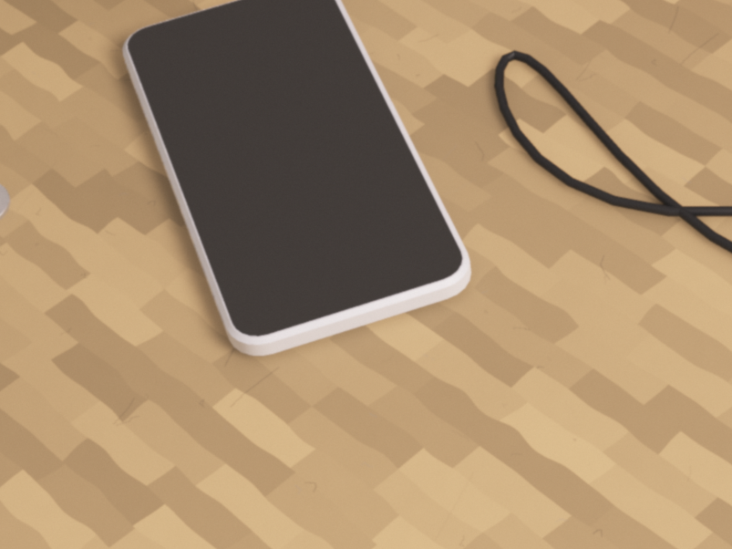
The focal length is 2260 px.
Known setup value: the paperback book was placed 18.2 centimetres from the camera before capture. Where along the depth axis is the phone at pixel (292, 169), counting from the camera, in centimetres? It's about 72.1 centimetres away.
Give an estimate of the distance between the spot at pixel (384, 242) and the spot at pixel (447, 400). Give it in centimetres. About 6.2 centimetres.
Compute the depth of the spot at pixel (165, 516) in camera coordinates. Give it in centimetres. Close to 64 centimetres.
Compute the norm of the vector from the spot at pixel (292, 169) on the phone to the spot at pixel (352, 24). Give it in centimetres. 7.3 centimetres
